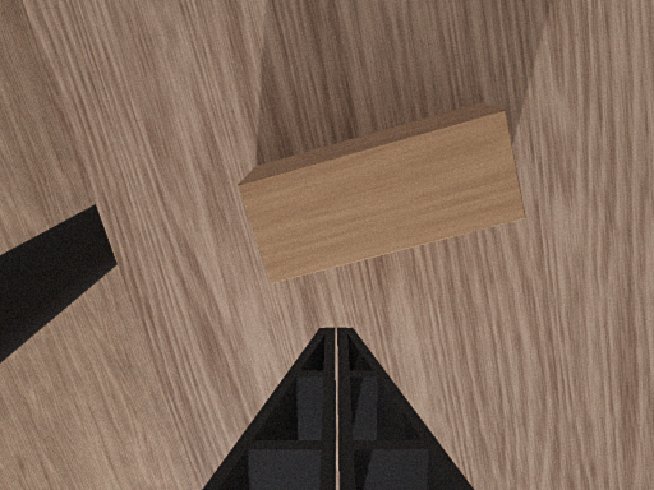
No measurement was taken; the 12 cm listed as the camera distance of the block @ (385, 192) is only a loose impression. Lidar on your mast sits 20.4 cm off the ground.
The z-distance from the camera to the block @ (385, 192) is 27.7 cm.
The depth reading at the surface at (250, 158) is 33 cm.
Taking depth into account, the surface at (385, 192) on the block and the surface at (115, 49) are 17.3 cm apart.
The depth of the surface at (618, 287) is 34.4 cm.
